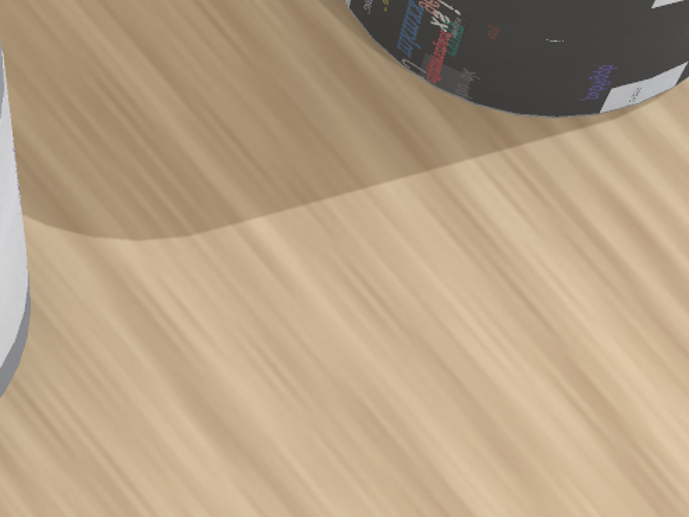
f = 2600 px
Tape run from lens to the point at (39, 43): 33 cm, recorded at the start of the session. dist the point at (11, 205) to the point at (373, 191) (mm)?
68 millimetres
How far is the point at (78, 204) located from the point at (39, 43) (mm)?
22 millimetres
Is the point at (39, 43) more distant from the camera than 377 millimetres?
No
